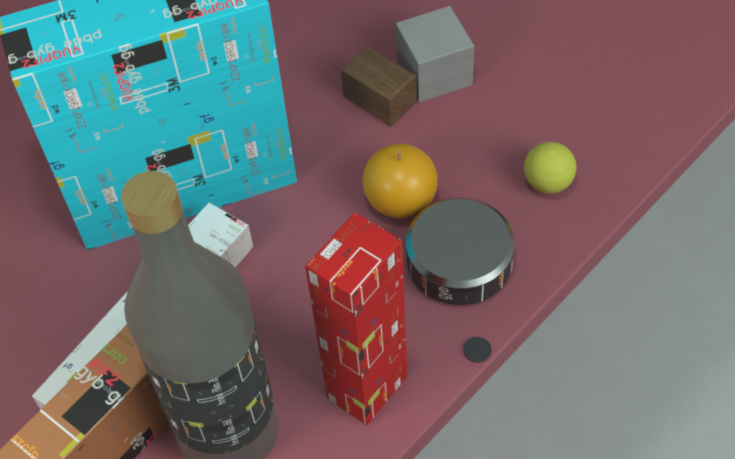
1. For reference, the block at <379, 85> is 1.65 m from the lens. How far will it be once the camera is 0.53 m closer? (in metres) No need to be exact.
1.12 m
